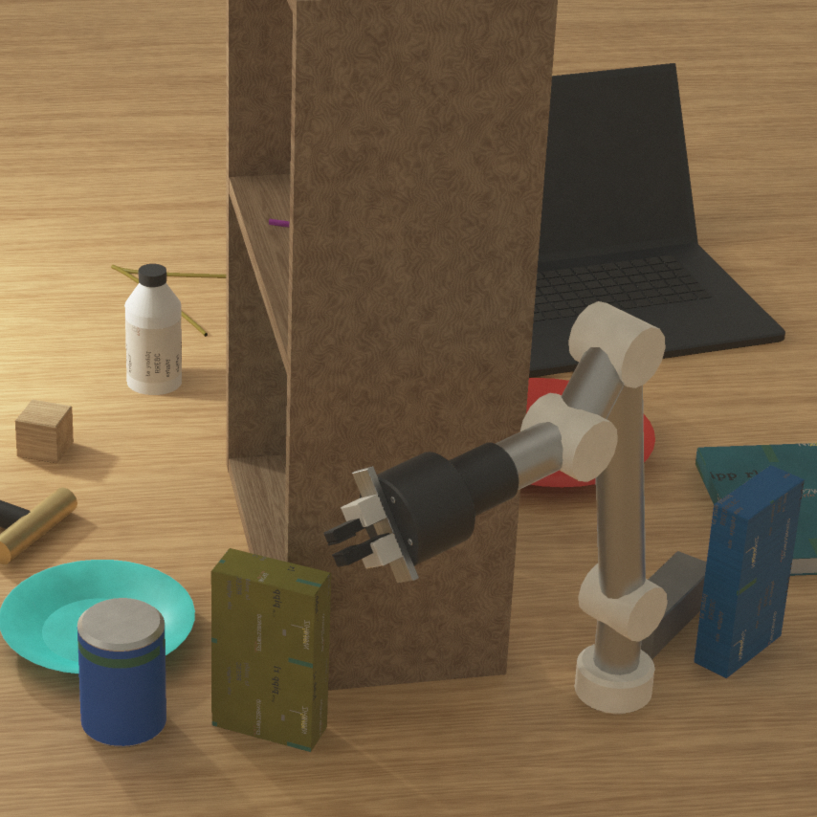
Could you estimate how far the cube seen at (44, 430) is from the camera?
About 2.37 m.

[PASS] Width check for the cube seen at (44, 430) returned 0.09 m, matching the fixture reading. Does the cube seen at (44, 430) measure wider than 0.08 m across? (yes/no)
yes

